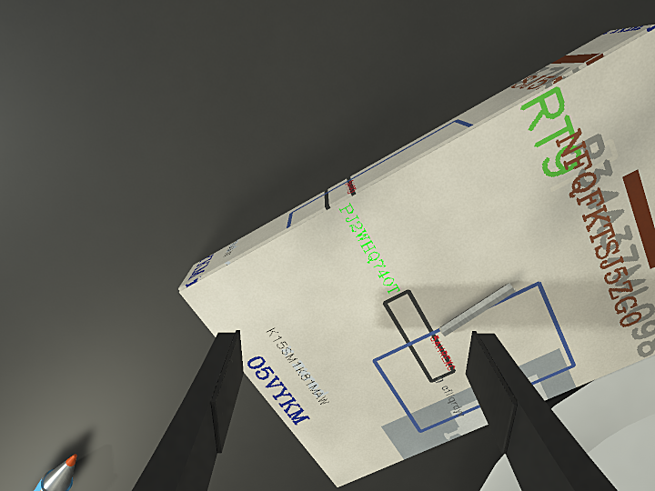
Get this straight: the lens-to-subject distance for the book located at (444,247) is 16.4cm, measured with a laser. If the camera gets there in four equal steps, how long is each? That would be 4.1cm.
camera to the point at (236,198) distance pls The depth is 18cm.
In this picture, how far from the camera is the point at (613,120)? The depth is 14.7cm.
